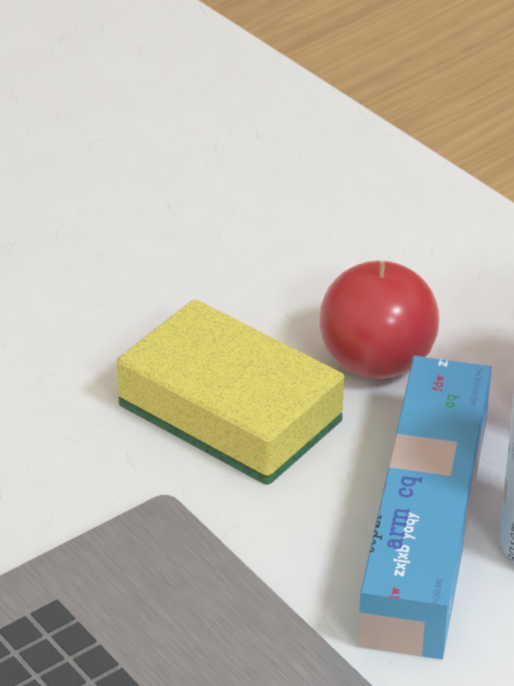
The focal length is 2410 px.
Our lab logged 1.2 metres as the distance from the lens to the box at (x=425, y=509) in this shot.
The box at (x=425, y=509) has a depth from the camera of 1.2 metres.
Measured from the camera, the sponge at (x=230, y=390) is 1.28 metres away.
